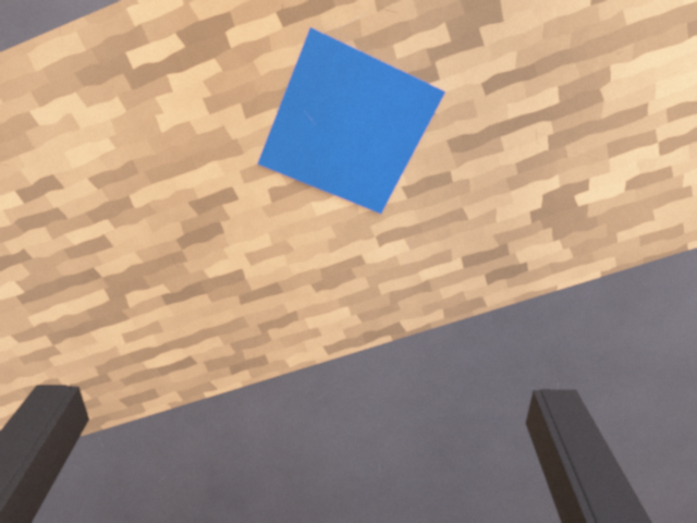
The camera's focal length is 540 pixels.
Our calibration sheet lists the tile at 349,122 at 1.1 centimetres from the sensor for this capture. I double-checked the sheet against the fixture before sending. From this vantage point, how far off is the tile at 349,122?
1.1 centimetres can't be right. It looks like about 30.4 centimetres.

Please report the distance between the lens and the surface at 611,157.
32.3 centimetres

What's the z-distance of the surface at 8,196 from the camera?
32 centimetres

